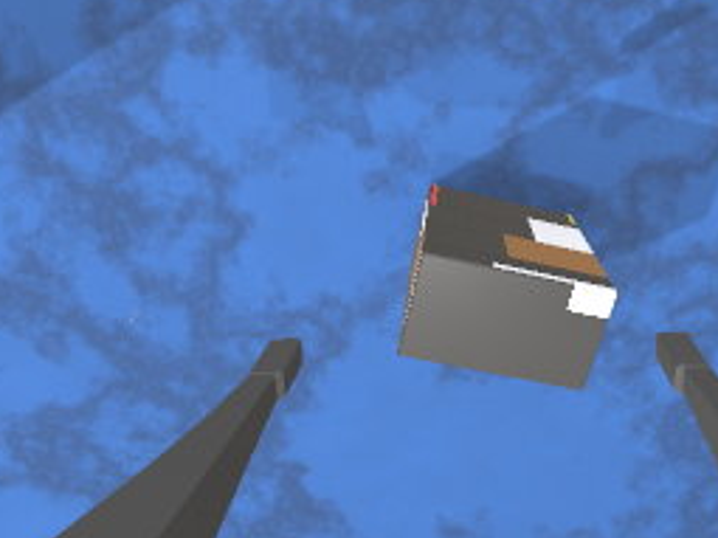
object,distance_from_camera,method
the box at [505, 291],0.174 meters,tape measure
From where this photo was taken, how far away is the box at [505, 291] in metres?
0.174 m
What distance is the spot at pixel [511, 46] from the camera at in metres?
Around 0.209 m
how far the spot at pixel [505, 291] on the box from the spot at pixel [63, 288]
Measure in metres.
Around 0.198 m
